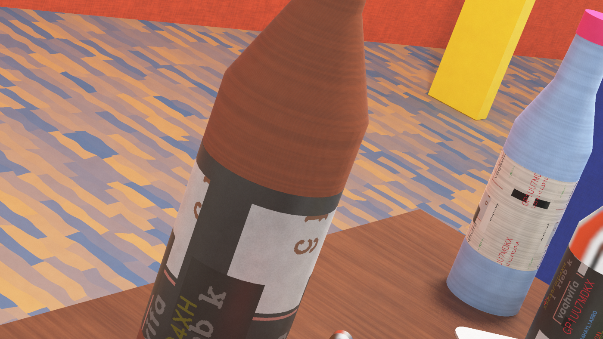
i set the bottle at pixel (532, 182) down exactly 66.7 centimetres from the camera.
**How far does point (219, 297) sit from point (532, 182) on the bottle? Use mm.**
261

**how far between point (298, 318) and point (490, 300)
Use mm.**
134

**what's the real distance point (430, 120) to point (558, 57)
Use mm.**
1289

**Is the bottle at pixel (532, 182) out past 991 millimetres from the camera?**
no

